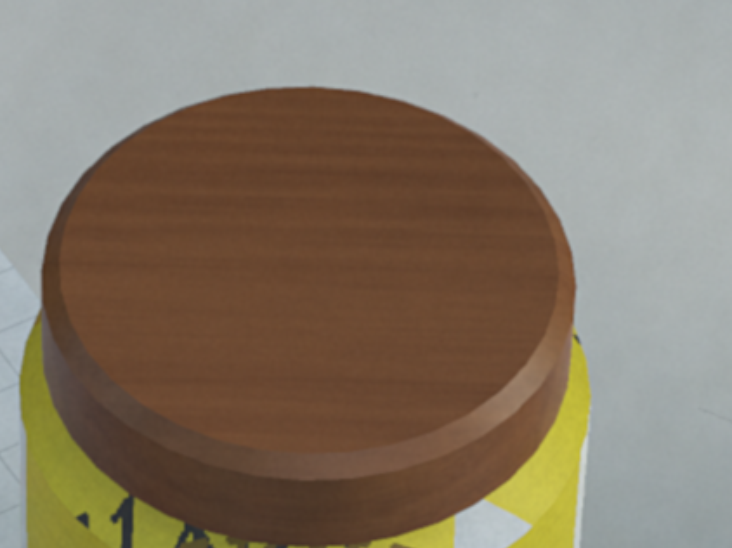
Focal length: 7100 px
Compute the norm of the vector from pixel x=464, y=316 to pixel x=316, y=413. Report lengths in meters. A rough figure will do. Measured in 3D, the distance from pixel x=464, y=316 to pixel x=316, y=413 is 0.02 m.
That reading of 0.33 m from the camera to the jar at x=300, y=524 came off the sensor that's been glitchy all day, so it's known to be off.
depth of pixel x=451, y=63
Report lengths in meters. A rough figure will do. In camera coordinates, pixel x=451, y=63 has a depth of 0.93 m.
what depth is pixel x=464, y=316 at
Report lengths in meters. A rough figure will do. The distance between the lens and pixel x=464, y=316 is 0.77 m.
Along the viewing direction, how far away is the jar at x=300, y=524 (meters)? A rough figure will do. The distance between the lens and the jar at x=300, y=524 is 0.76 m.
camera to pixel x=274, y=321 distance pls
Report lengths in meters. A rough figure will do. Measured from the camera, pixel x=274, y=321 is 0.77 m away.
